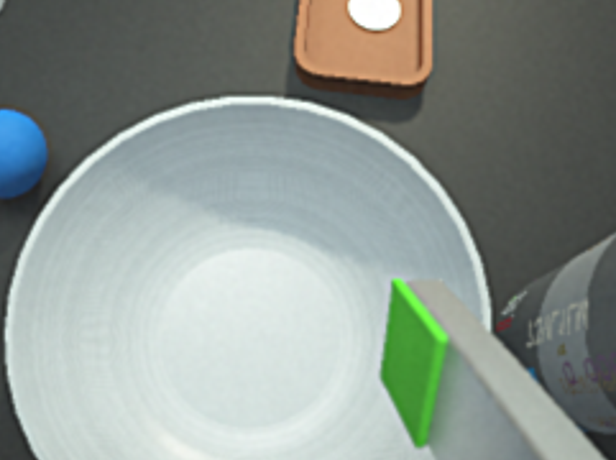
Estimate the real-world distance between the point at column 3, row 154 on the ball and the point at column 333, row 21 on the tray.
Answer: 6.6 inches
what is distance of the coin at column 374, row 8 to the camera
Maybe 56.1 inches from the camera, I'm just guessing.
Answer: 11.4 inches
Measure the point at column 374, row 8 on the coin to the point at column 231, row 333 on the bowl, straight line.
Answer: 6.7 inches
